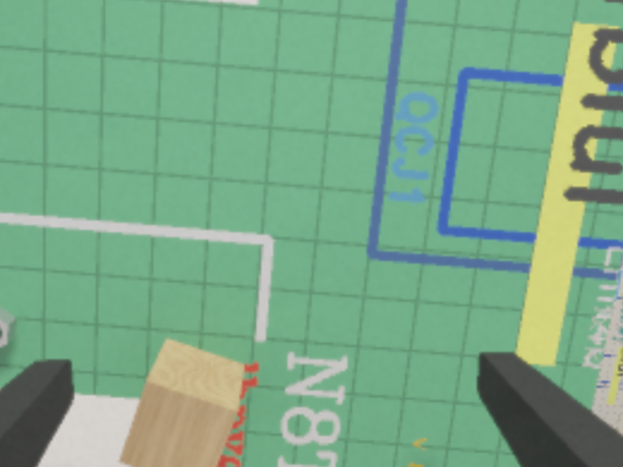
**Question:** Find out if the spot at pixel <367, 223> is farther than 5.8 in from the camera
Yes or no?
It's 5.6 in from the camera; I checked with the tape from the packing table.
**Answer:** No.

